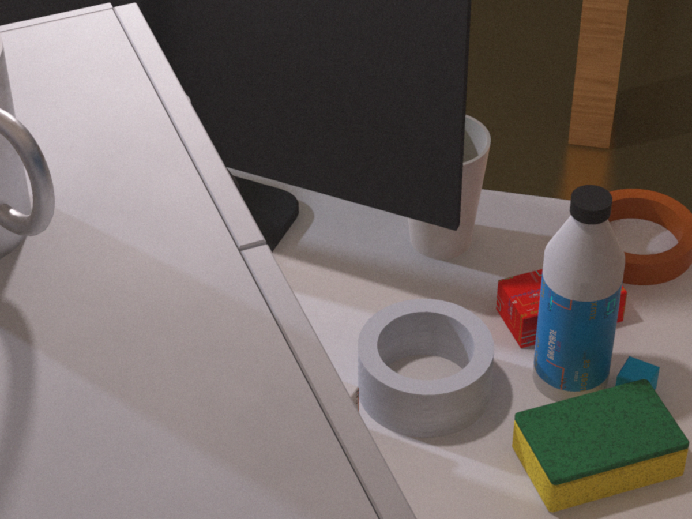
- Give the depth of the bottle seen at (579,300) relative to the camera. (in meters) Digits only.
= 1.233
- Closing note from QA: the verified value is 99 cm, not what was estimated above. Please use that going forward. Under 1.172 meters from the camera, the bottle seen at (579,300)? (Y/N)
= Y
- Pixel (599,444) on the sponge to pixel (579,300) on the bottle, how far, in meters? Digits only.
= 0.087
